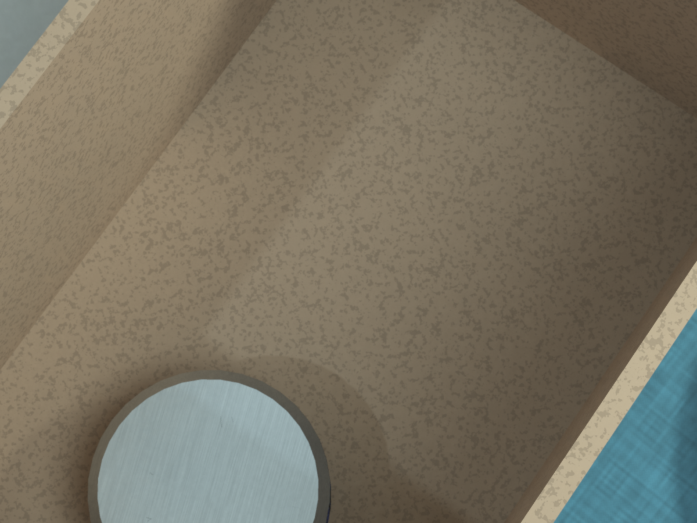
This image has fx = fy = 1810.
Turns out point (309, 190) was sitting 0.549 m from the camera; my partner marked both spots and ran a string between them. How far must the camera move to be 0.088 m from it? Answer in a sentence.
Going by the figure you gave, it's 0.461 m.
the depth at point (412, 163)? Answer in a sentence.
It's 0.551 m away.
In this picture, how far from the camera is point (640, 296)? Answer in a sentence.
It's 0.542 m away.
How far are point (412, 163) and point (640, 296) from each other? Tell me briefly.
Straight line: 0.079 m.
